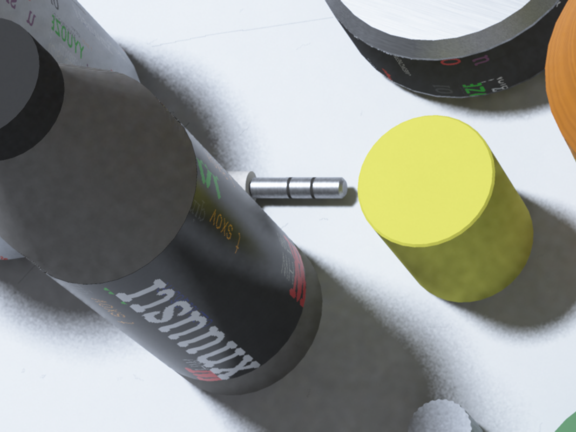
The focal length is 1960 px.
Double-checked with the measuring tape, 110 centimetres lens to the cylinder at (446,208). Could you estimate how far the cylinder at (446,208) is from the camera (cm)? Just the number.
110
